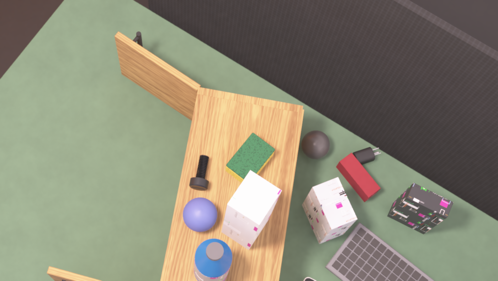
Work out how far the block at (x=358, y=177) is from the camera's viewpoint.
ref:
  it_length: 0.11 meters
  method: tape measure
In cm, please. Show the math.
Actual span = 11.0 cm (from the question)
Edges: (343, 158), (372, 195)
Apparent span = sqrt((372 - 343)**2 + (195 - 158)**2) = 47 px
Focal length ~ 790 px
Depth = focal length * actual span / apparent span = 790 * 11.0 / 47 = 184.9 cm
